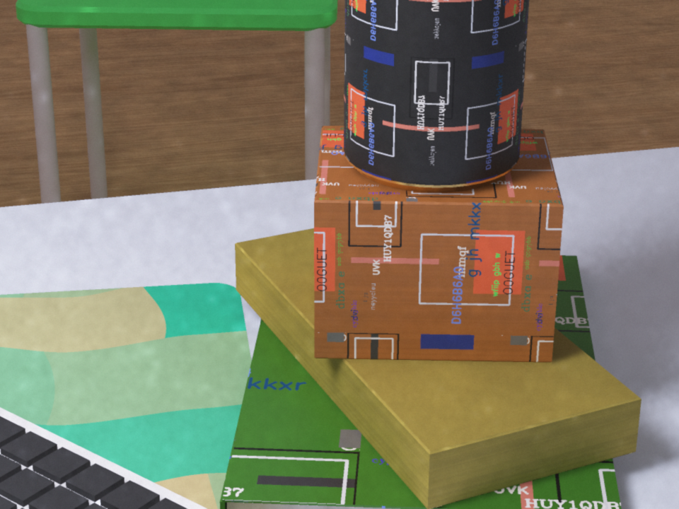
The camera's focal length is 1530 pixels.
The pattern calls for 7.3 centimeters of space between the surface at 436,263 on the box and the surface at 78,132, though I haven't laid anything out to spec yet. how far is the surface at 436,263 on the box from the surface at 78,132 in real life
235.9 centimeters
